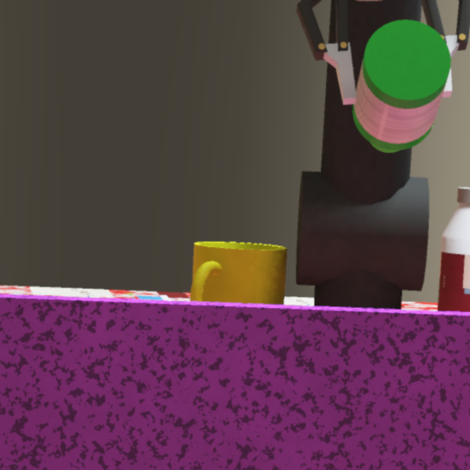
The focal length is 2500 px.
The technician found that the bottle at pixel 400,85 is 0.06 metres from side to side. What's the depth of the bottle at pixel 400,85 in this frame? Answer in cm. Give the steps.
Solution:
True span = 6.0 cm (as stated)
Opposite edges: (359, 76), (441, 96)
Span in the image = √((441 − 359)² + (96 − 76)²) = 84 px
Distance = focal length × true span / span in the image = 2500 × 6.0 / 84 = 178.6 cm
